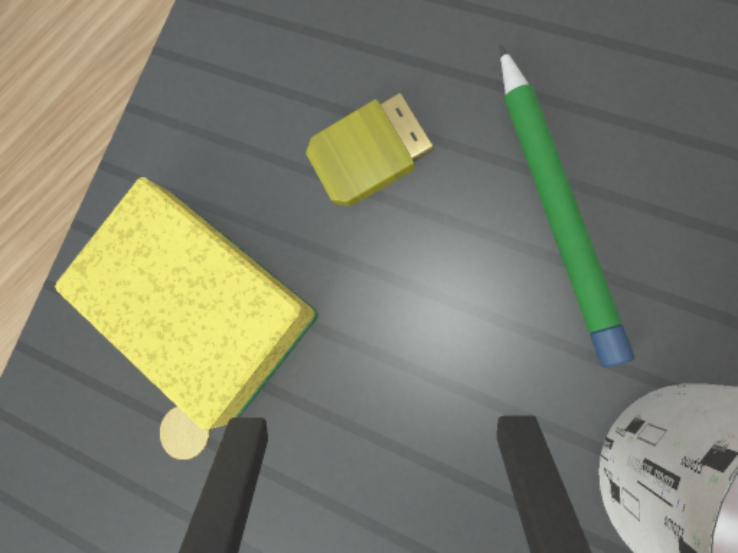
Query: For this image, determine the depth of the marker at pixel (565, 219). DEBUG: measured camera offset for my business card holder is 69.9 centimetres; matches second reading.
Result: Estimated at 22 centimetres.
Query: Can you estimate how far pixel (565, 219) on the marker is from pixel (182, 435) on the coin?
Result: Looks like 19.4 centimetres.
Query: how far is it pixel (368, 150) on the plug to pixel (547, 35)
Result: Looks like 9.8 centimetres.
